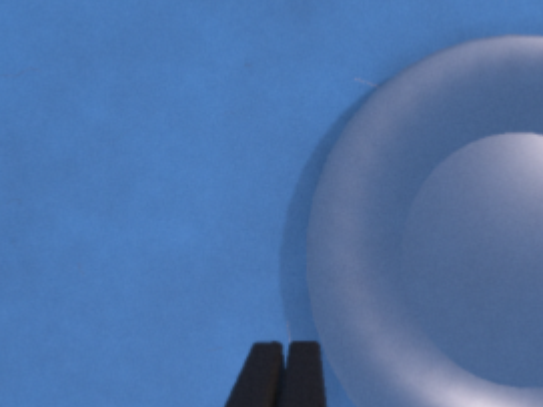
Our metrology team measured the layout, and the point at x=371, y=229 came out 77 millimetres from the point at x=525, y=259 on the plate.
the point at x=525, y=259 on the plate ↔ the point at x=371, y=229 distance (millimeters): 77
